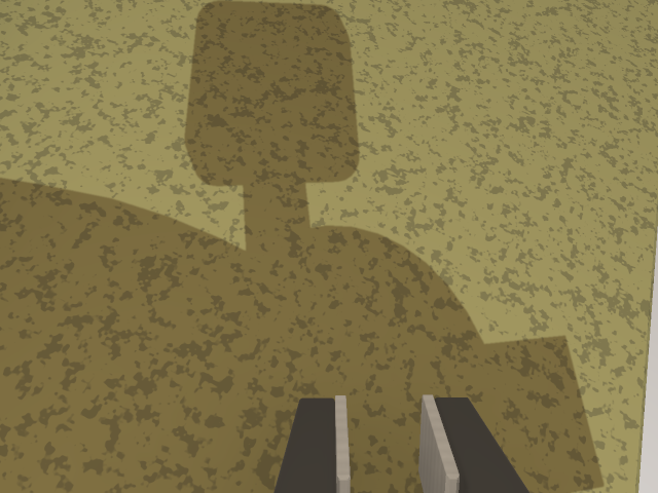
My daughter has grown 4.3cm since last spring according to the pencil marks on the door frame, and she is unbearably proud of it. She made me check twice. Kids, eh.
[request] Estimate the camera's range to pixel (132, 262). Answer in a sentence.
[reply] Pixel (132, 262) is at a depth of 12.8cm.
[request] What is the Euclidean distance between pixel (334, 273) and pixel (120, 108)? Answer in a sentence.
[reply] Between pixel (334, 273) and pixel (120, 108), the distance is 6.9cm.
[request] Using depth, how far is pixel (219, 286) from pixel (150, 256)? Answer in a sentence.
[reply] From pixel (219, 286) to pixel (150, 256) it is 1.6cm.
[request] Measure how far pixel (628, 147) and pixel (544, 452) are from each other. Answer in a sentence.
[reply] The Euclidean distance from pixel (628, 147) to pixel (544, 452) measures 10.3cm.
